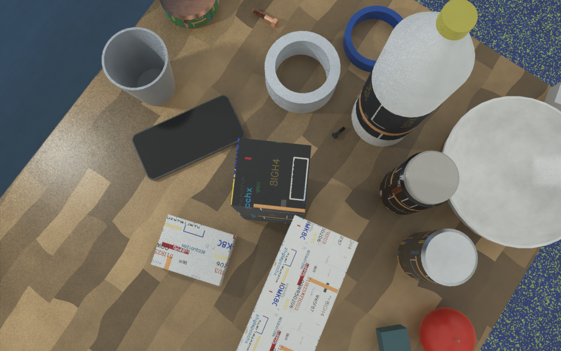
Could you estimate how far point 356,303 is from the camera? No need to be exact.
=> Around 0.68 meters.
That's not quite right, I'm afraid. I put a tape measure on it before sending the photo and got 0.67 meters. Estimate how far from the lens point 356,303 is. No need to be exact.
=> 0.67 meters.
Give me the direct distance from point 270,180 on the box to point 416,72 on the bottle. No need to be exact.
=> Around 0.17 meters.
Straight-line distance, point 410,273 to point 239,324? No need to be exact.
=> Around 0.24 meters.
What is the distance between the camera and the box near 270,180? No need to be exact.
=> Around 0.48 meters.
